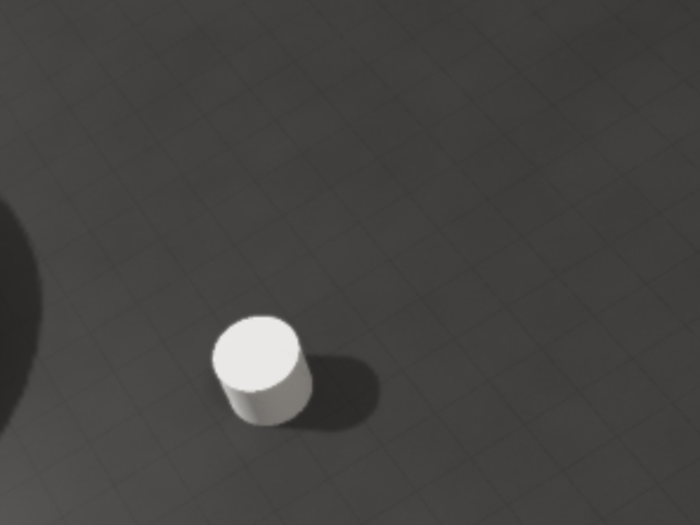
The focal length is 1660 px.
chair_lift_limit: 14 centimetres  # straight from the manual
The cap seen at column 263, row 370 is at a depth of 40 centimetres.
